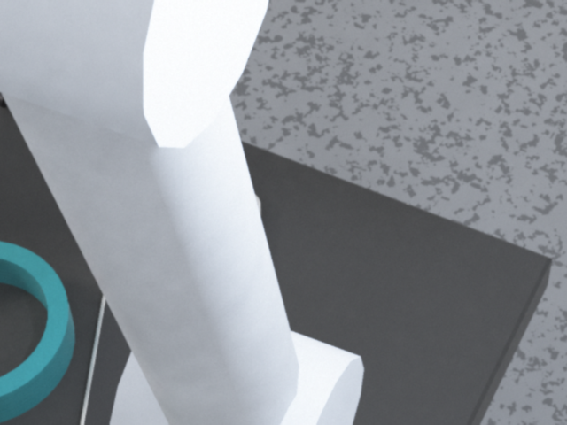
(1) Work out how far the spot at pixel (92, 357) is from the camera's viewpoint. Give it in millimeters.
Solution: Approx. 827 mm.
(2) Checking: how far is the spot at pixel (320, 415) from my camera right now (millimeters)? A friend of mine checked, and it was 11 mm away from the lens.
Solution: It looks closer to 569 mm, so I'd double-check that 11 mm.
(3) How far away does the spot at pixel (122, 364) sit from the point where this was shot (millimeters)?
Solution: Approx. 823 mm.
